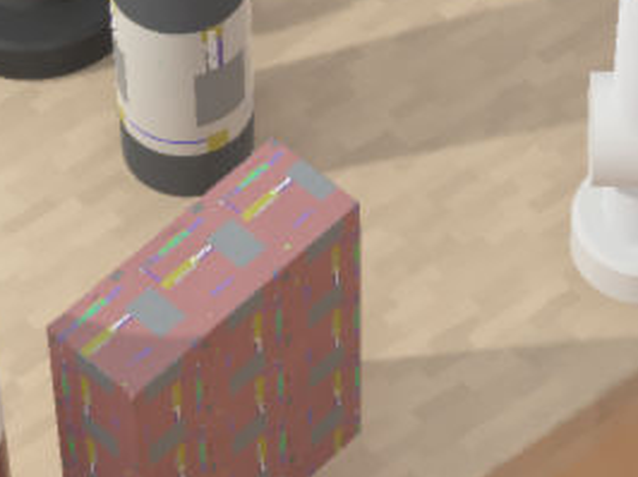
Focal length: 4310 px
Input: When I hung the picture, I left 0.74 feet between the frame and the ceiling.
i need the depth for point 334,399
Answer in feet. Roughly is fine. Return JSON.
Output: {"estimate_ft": 8}
